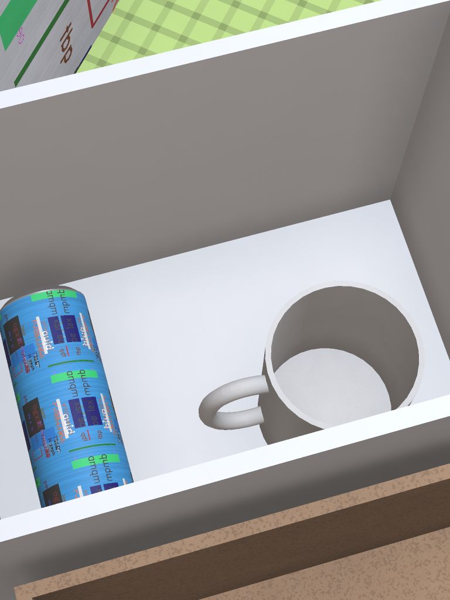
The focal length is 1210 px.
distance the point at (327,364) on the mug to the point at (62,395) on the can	164 mm
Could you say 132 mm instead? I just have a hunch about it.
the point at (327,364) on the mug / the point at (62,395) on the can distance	164 mm
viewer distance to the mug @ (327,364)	731 mm
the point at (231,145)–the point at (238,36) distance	91 mm
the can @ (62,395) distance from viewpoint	671 mm
